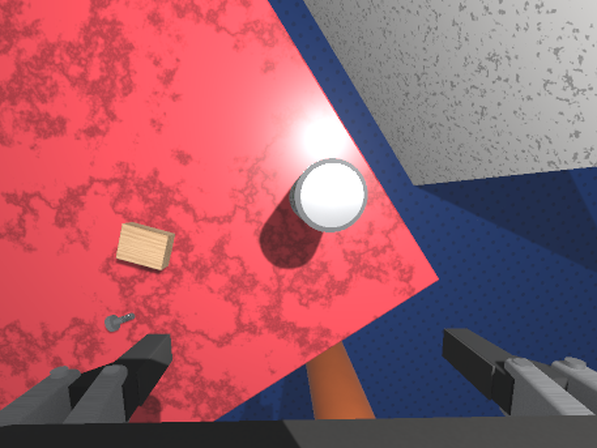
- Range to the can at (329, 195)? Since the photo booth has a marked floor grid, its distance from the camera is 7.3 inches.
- 7.3 inches
